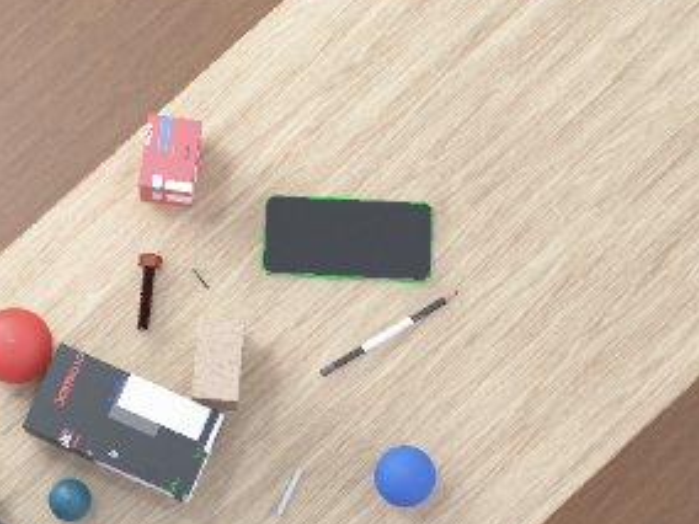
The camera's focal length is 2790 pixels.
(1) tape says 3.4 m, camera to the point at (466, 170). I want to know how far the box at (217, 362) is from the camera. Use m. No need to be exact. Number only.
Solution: 3.2
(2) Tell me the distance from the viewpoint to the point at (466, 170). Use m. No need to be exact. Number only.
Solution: 3.4
